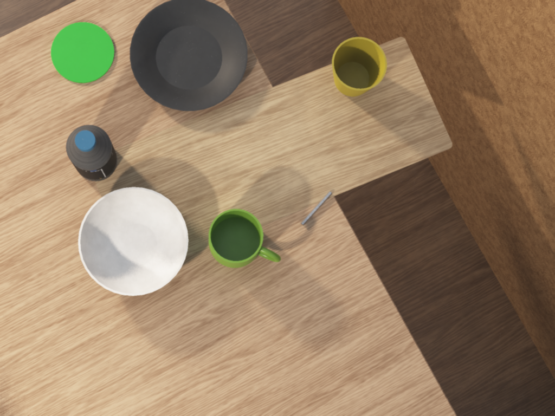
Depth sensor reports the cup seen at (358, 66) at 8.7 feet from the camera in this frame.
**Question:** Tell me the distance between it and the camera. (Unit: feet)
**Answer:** The answer is 8.7 feet.

